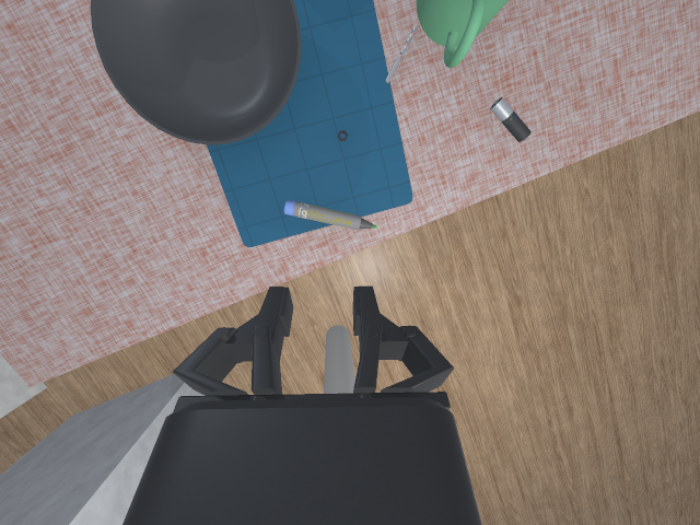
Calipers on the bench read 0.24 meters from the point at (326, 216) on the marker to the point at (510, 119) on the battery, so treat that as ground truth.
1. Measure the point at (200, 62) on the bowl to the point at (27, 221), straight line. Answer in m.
0.274 meters
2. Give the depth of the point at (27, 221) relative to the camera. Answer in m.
0.308 meters
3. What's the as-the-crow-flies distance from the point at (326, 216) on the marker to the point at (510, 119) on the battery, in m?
0.24 meters
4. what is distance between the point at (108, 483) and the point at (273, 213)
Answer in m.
0.816 meters
